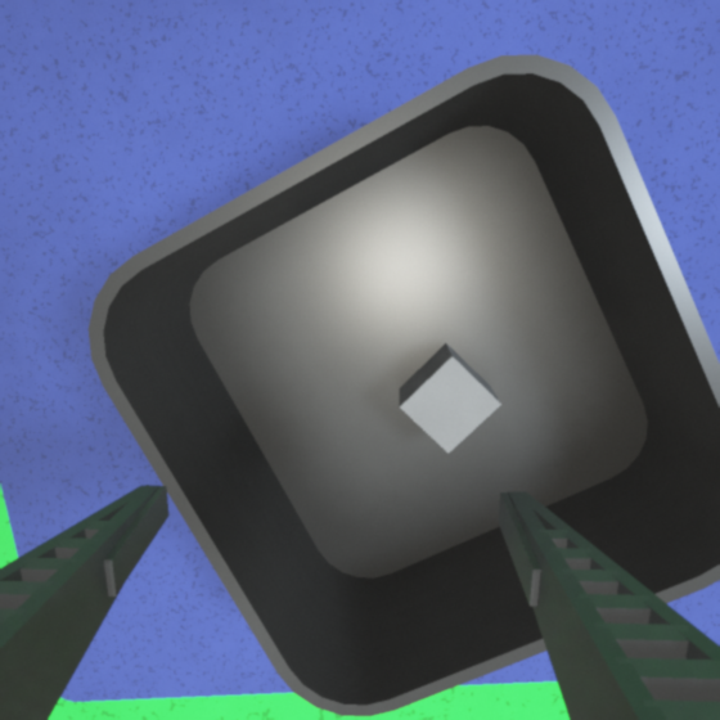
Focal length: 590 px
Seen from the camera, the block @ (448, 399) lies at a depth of 23.2 centimetres.
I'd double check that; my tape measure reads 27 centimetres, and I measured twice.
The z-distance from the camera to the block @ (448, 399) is 27 centimetres.
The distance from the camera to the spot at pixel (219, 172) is 29.3 centimetres.
